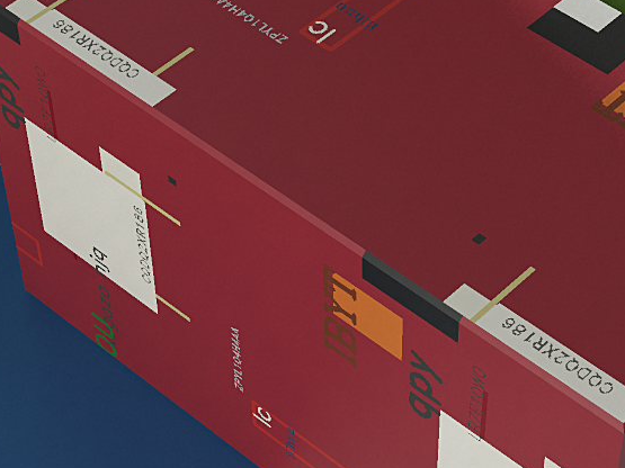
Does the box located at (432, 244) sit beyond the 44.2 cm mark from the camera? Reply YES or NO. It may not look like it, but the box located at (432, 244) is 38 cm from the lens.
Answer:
NO
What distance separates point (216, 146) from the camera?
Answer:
approx. 39.9 cm
